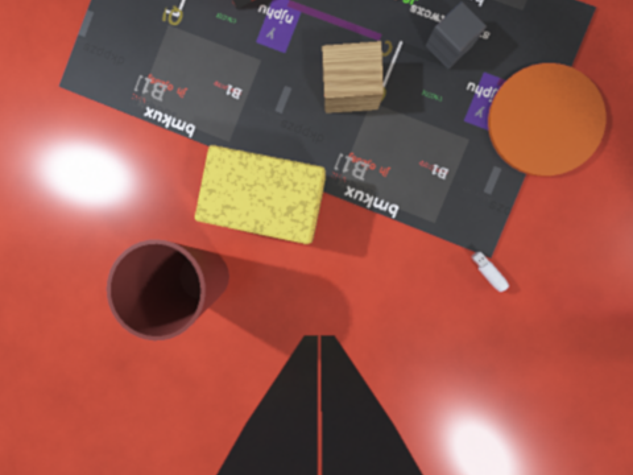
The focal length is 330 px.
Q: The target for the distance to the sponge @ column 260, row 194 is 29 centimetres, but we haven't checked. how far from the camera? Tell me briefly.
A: Roughly 26.7 centimetres from the viewpoint.
